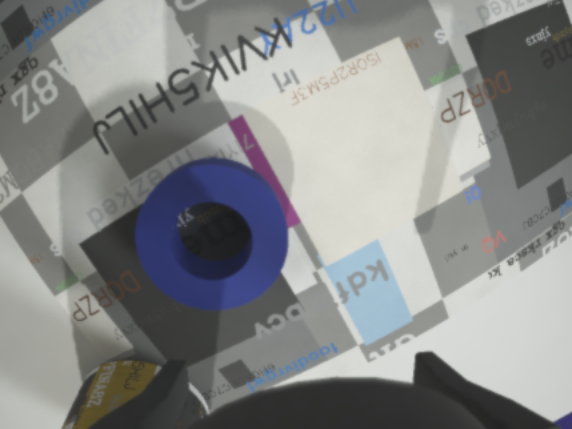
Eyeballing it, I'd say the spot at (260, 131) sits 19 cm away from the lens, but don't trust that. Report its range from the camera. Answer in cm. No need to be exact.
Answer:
15 cm
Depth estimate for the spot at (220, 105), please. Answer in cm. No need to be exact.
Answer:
15 cm
